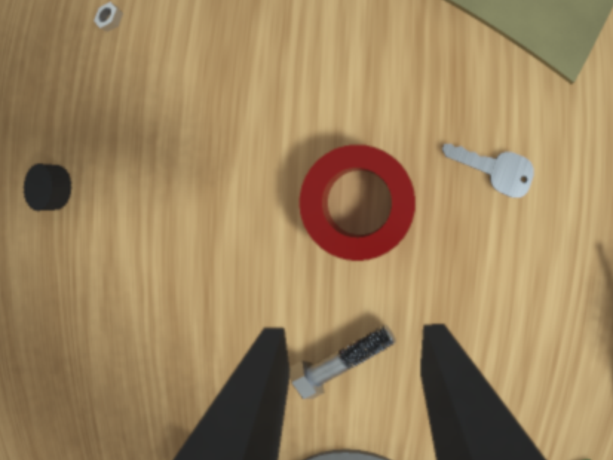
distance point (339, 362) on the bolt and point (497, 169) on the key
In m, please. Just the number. 0.124
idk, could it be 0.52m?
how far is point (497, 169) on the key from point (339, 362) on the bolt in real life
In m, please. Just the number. 0.124
